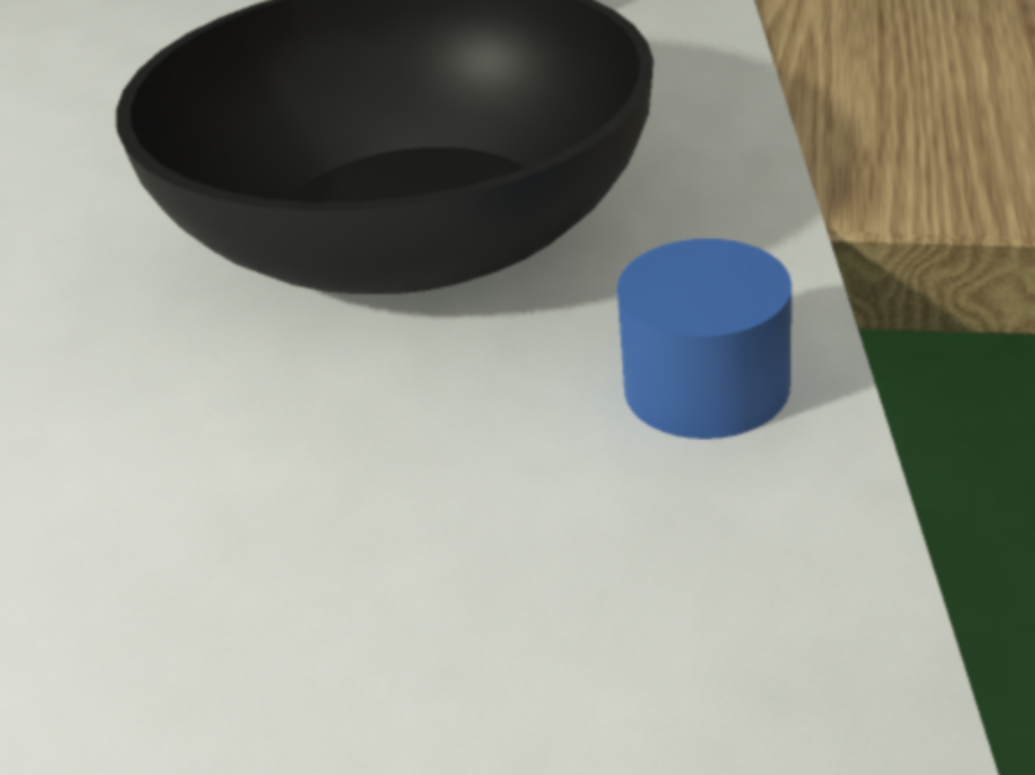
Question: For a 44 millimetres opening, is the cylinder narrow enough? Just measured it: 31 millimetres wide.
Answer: yep

